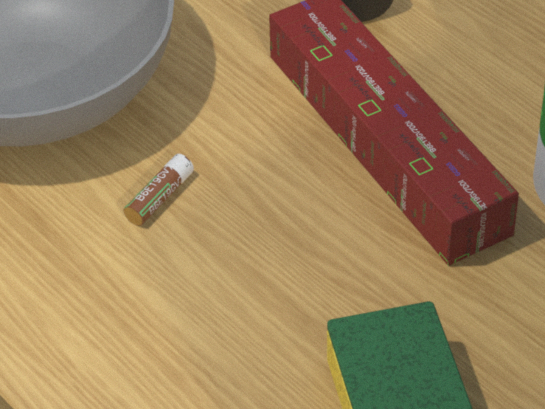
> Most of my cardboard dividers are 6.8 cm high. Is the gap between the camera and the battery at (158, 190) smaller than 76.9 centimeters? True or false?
False.
